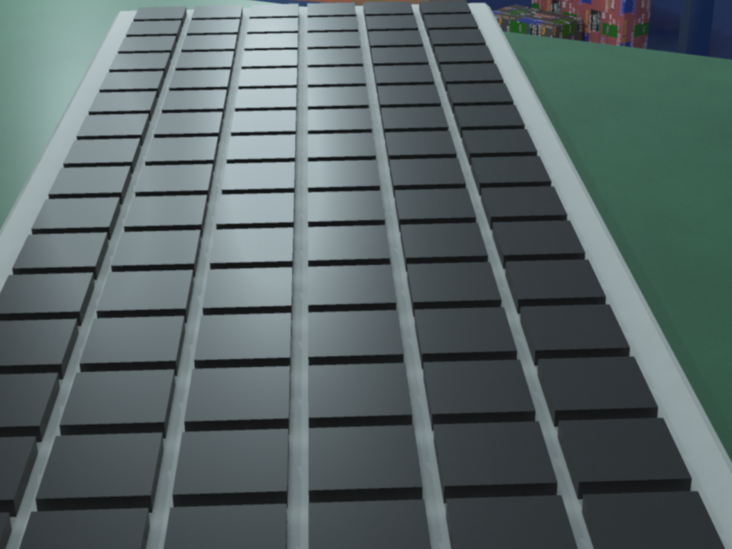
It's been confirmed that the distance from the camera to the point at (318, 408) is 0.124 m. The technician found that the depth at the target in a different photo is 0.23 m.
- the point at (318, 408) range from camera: 0.124 m
